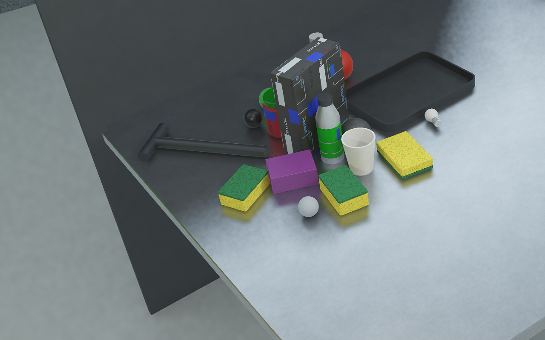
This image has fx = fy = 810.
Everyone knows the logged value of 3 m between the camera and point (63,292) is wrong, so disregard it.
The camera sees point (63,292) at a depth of 2.6 m.
